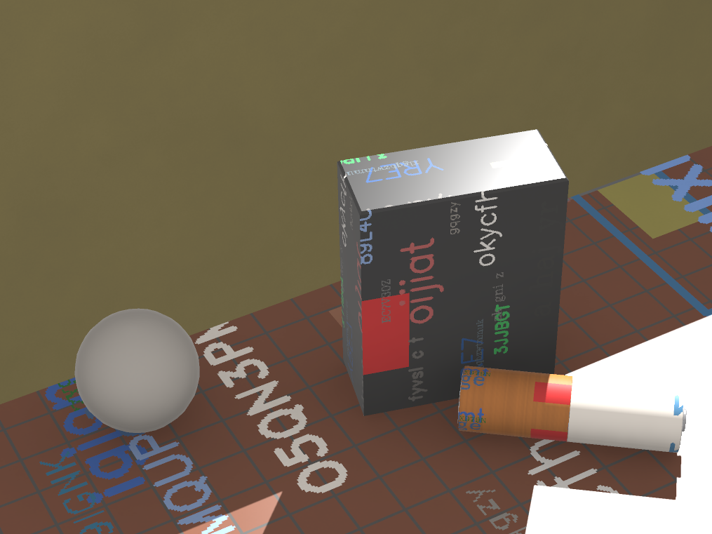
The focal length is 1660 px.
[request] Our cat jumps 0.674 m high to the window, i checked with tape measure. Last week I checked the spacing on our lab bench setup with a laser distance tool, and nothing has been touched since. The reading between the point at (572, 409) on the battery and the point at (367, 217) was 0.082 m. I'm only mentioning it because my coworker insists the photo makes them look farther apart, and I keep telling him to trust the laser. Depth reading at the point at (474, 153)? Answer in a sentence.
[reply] Measured from the camera, the point at (474, 153) is 0.46 m away.
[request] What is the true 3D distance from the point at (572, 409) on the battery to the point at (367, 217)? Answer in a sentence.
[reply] Taking depth into account, the point at (572, 409) on the battery and the point at (367, 217) are 0.082 m apart.
